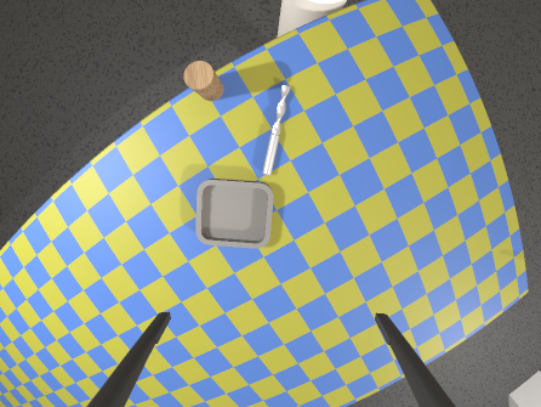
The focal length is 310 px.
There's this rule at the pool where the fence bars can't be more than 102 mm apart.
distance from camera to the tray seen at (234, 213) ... 390 mm
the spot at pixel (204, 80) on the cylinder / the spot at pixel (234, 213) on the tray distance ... 171 mm
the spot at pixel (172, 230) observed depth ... 395 mm
